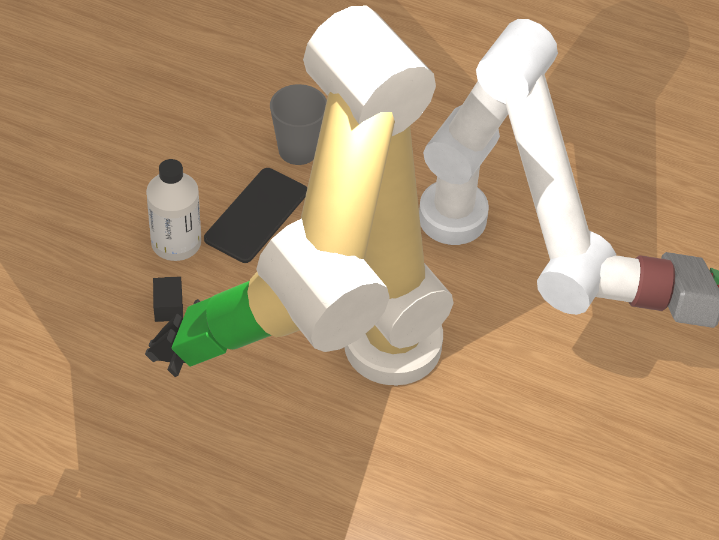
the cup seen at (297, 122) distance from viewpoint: 244 centimeters.
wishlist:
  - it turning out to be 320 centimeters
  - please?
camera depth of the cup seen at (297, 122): 244 centimeters.
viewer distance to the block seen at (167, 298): 224 centimeters.
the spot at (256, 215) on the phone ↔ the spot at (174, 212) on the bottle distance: 15 centimeters.
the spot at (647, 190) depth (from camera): 242 centimeters.
